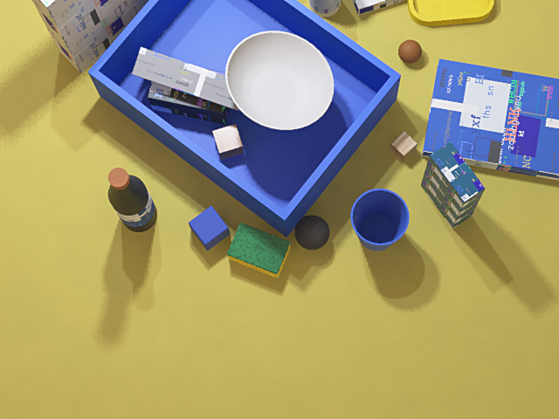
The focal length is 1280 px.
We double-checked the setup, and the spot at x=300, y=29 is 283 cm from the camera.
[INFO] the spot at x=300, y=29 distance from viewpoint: 283 cm
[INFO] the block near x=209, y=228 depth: 272 cm
